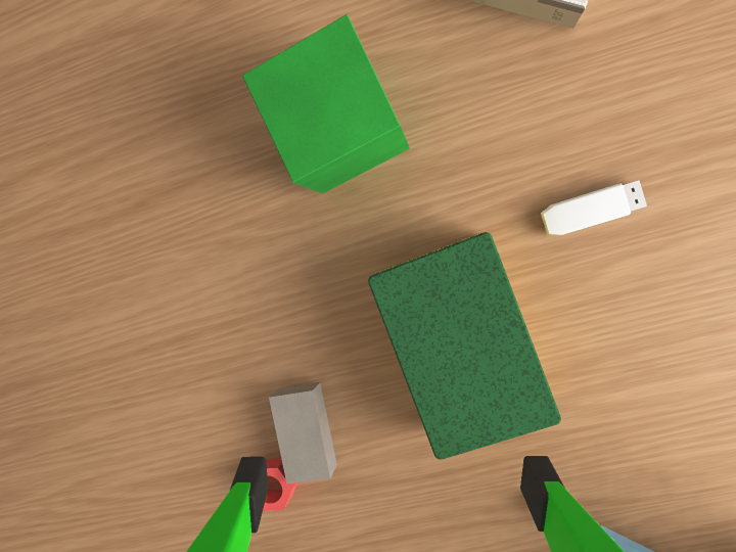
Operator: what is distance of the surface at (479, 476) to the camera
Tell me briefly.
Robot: 11.2 inches from the camera.
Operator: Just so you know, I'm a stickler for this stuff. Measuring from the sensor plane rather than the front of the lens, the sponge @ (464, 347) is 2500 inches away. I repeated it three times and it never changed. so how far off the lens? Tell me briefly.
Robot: It looks closer to 9.5 inches, so I'd double-check that 2500 inches.
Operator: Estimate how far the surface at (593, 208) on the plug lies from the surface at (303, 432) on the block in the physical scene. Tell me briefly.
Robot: Close to 7.9 inches.
